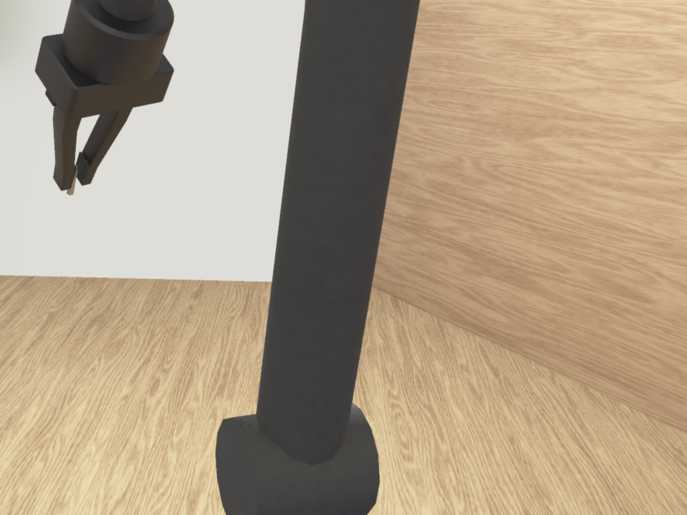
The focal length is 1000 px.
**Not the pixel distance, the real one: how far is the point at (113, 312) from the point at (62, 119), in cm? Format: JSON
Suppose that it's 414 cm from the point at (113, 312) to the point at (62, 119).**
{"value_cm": 414}

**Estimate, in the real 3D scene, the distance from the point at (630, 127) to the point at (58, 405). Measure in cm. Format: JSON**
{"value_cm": 239}

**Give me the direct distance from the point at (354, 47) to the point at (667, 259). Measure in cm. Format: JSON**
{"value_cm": 349}

